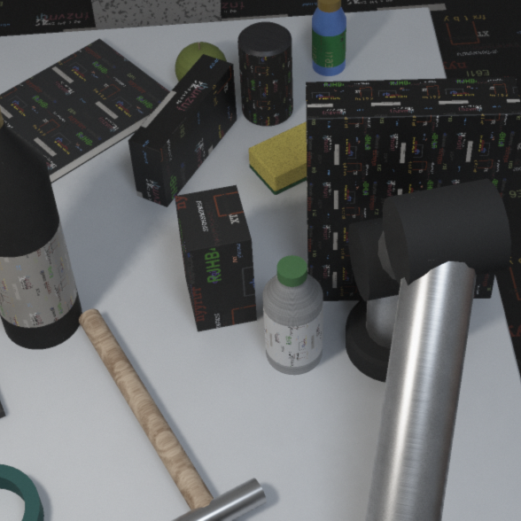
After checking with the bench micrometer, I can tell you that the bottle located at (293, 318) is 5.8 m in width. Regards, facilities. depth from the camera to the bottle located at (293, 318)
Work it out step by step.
5.8 m can't be right, so I'll go by the picture.
Actual span ≈ 5.8 cm
Opposite edges: (264, 314), (322, 314)
Span in pixels = 322 - 264 = 58 px
Focal length ≈ 1170 px
Depth = focal length * actual span / span in pixels = 1170 * 5.8 / 58 = 117.0 cm
